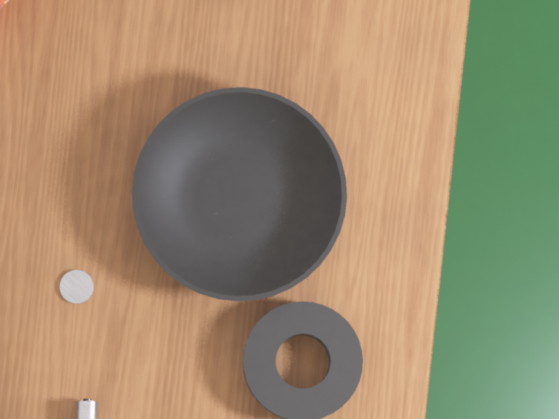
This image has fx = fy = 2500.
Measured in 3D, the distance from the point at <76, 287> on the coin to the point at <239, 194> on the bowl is 0.1 m.
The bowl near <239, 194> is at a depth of 1.5 m.
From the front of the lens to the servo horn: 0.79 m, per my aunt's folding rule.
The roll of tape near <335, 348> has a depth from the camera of 1.5 m.
